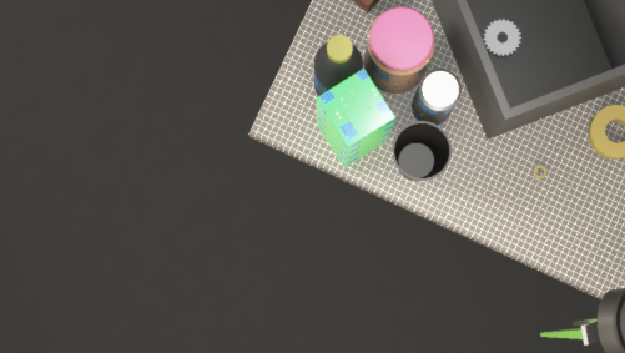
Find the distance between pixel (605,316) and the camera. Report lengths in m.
1.52 m.

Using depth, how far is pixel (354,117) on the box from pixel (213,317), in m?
Around 1.01 m.

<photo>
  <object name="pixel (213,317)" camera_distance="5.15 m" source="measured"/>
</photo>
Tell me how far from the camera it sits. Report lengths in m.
According to the information above, 5.15 m.

